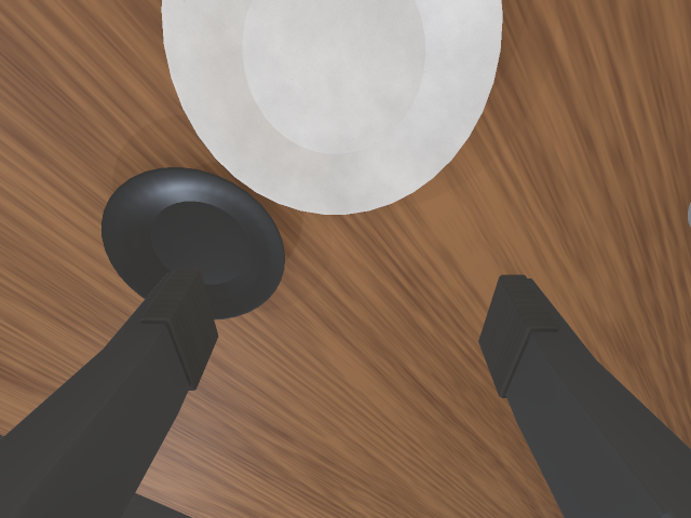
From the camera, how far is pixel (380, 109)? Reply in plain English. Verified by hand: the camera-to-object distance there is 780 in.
Roughly 11.7 in. The 780 in figure must have the wrong number or unit.
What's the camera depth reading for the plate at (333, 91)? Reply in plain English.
11.4 in or so.
